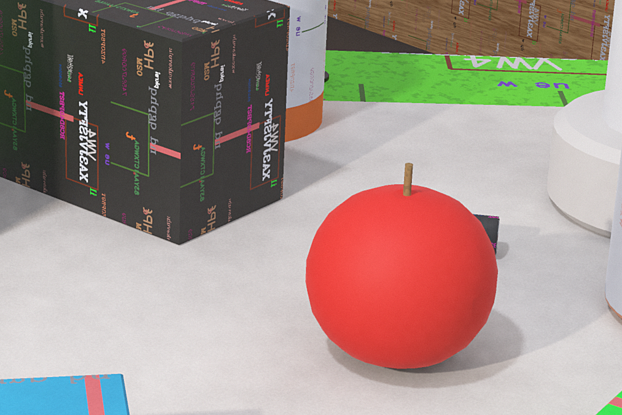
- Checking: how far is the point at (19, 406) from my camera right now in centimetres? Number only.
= 46.5
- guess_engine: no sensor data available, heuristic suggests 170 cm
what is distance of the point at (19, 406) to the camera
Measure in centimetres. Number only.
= 46.5
